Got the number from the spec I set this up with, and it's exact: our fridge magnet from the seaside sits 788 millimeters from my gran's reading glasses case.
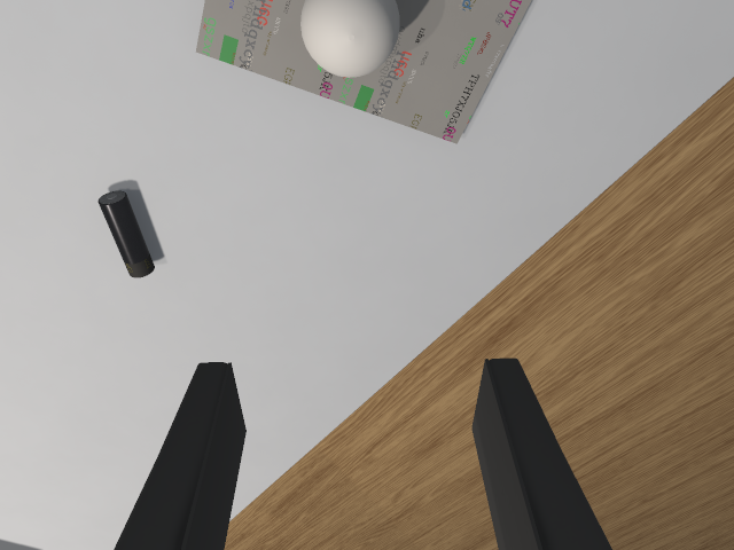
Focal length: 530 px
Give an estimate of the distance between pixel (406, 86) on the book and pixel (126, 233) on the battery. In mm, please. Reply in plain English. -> That's roughly 237 millimeters.
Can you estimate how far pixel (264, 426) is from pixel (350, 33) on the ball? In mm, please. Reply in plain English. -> My estimate is 445 millimeters.
